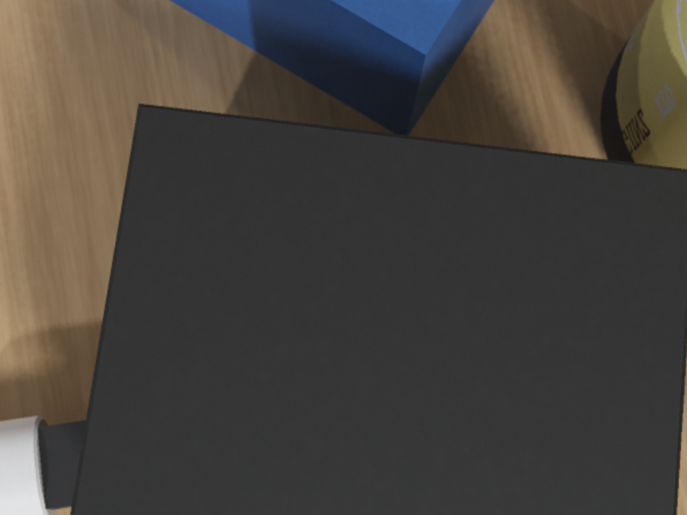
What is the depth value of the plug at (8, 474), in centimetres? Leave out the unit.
23.1
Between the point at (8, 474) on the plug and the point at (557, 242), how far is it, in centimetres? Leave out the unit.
11.5
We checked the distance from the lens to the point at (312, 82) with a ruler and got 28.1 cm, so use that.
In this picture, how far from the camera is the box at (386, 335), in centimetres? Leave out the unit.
20
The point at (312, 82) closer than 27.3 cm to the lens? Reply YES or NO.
NO.
